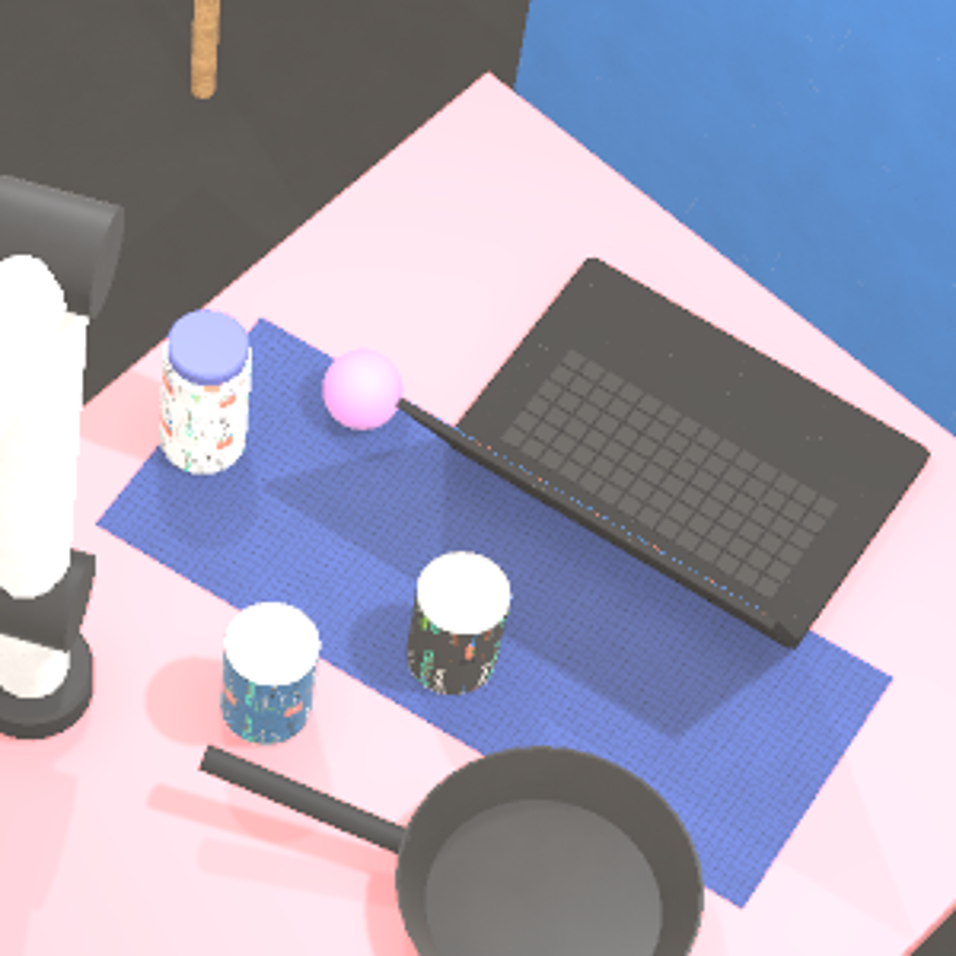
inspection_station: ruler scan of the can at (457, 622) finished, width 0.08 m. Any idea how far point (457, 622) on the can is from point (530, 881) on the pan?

It comes to 0.23 m.

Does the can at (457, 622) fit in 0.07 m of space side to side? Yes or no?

no

